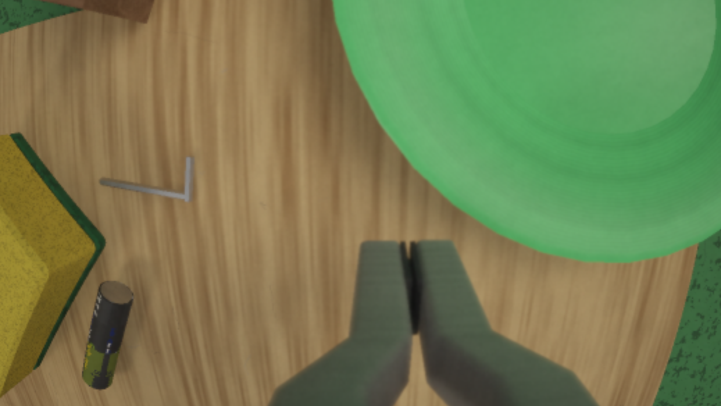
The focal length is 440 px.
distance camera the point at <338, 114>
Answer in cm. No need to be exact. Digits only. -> 13
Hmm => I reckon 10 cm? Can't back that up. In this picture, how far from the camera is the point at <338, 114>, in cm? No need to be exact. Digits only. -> 13
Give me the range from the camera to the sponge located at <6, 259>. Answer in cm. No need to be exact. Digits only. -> 11
